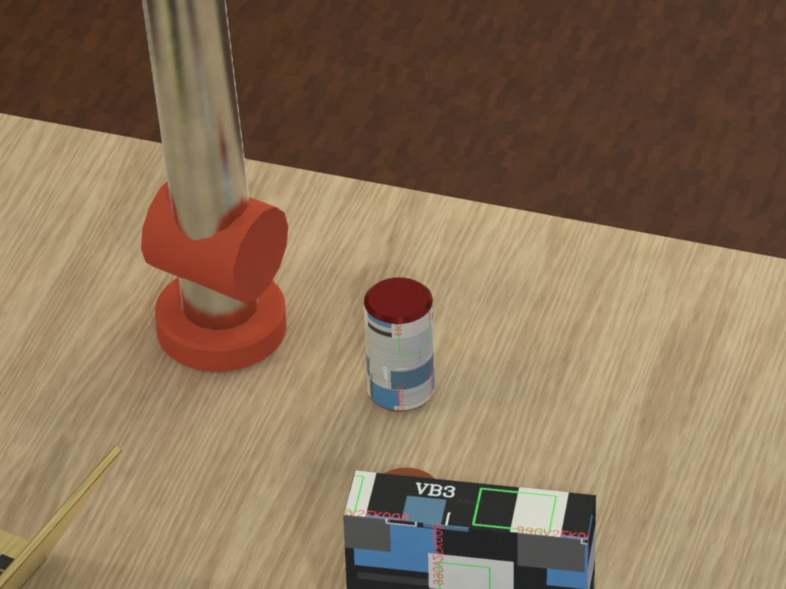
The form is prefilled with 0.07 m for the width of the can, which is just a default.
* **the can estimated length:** 0.13 m
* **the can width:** 0.06 m
